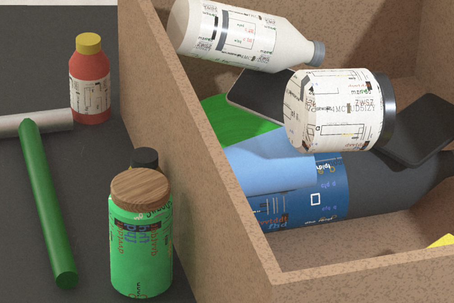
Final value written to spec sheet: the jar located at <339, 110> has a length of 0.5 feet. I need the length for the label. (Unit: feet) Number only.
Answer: 0.5
